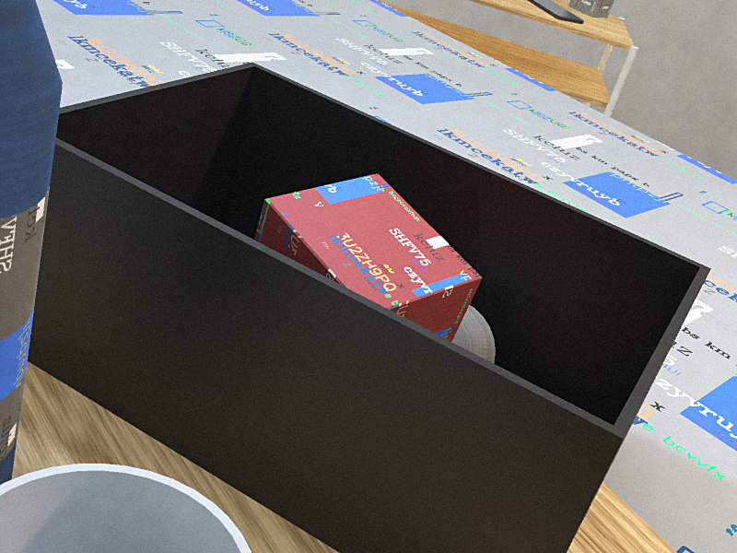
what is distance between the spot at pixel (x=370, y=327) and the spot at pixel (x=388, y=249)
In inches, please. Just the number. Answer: 2.5
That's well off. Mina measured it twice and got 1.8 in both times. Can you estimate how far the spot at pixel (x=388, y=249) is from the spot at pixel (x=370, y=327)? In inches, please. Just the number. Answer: 1.8
